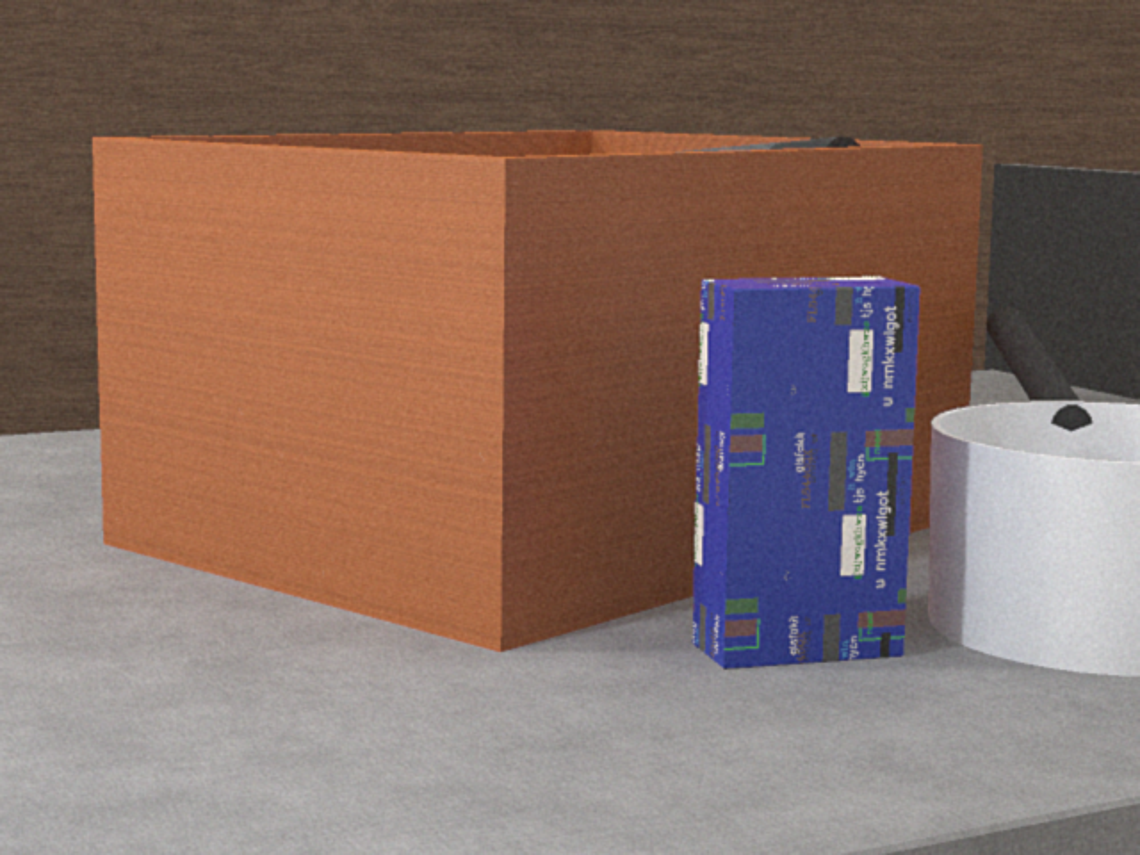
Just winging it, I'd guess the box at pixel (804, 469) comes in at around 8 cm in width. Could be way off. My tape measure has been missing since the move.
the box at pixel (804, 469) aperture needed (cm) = 9
